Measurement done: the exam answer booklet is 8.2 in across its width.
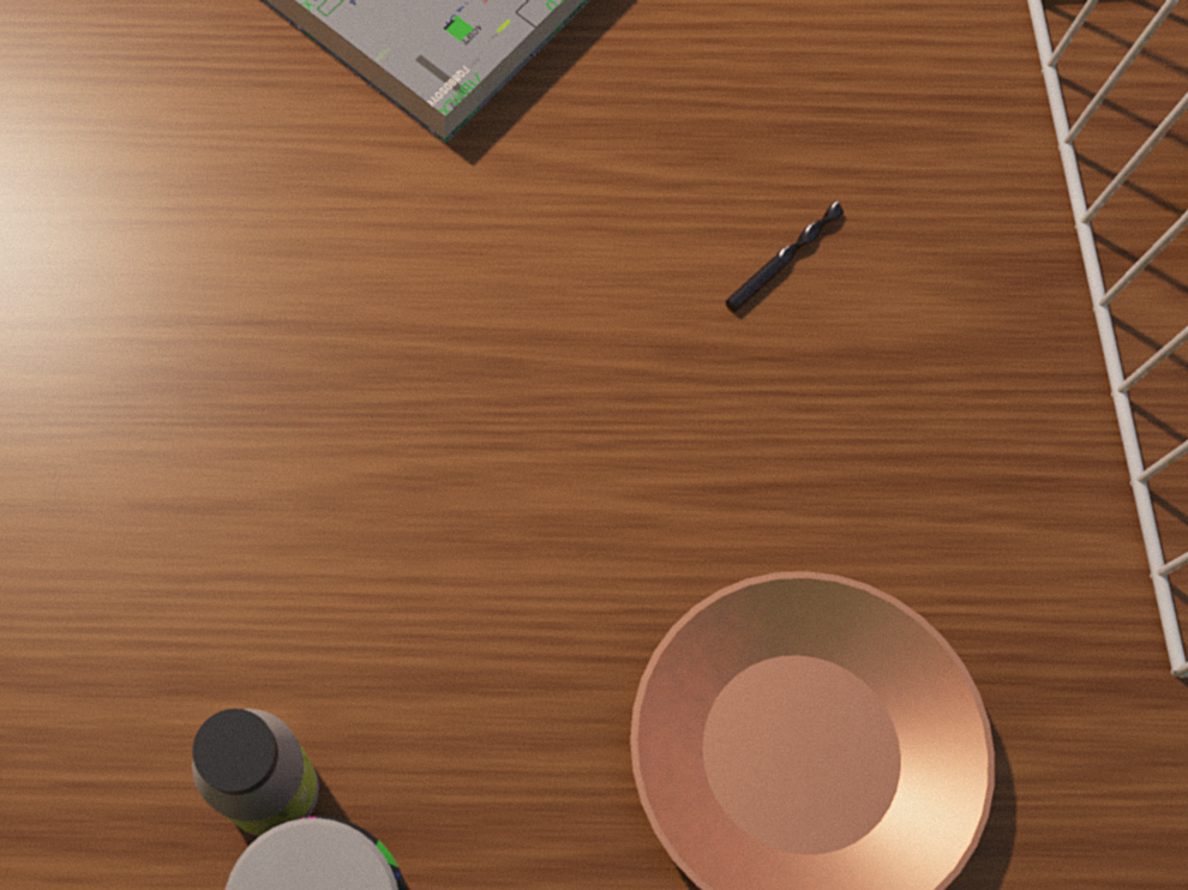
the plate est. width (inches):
6.1
